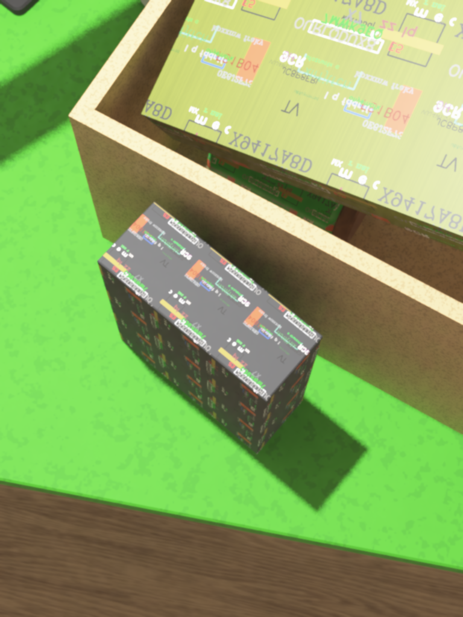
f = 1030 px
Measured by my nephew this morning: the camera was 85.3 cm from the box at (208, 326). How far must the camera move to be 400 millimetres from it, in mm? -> 453
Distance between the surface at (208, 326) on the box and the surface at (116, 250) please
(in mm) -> 103
